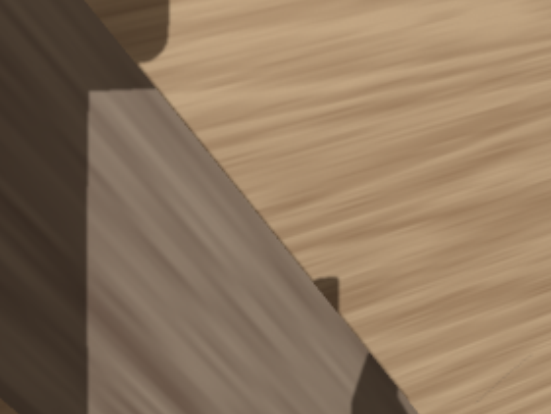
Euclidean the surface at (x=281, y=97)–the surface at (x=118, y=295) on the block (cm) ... 6
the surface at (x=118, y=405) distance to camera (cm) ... 12
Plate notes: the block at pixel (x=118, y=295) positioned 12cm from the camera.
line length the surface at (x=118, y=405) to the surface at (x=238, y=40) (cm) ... 8
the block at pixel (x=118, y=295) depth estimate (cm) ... 12
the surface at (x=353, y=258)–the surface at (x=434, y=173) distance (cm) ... 3
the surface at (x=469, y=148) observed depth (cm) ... 19
